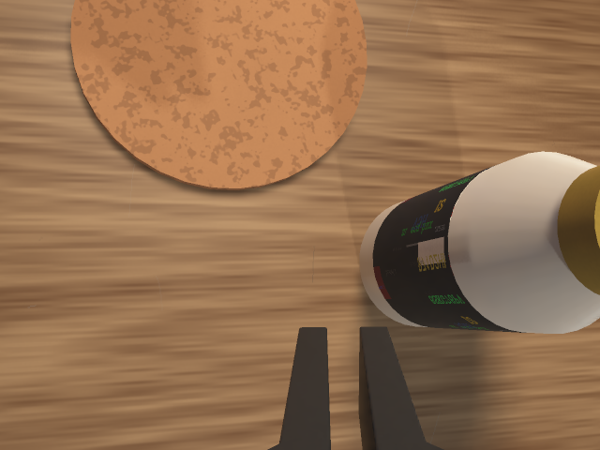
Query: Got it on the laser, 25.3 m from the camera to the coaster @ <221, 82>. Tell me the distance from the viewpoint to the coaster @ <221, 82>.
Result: 25.3 m can't be right. It looks like about 25.3 cm.
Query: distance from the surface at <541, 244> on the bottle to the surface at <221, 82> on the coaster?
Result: 13.3 cm
